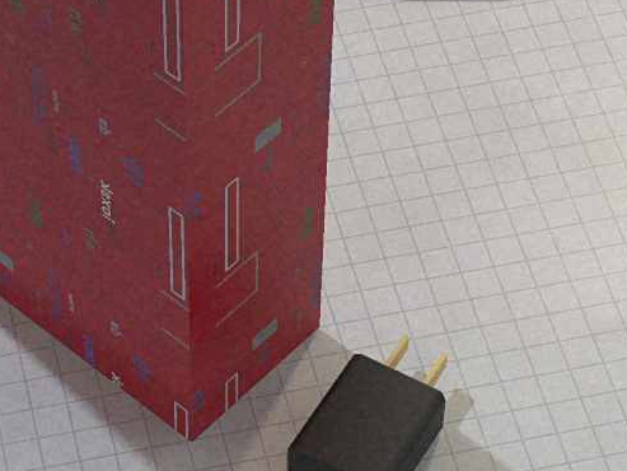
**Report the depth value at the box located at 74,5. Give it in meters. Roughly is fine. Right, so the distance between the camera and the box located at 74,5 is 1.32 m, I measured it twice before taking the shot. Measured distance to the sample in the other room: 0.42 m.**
1.32

